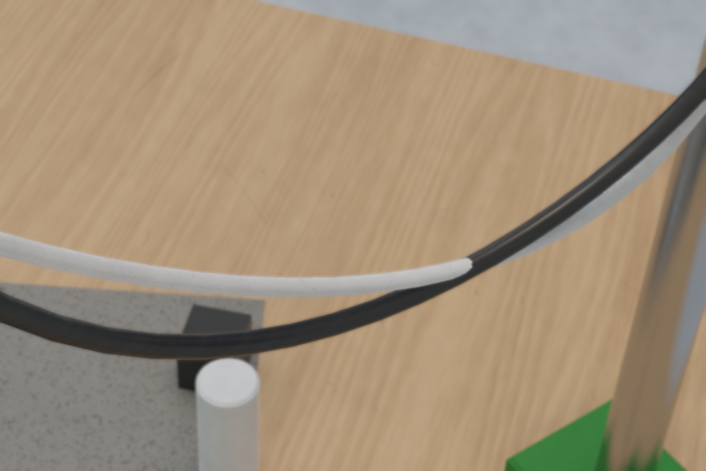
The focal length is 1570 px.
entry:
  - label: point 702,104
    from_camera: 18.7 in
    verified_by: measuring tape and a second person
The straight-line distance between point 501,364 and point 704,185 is 8.2 in.
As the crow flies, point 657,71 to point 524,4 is 7.3 in.
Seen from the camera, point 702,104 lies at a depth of 18.7 in.
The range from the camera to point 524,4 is 73 in.
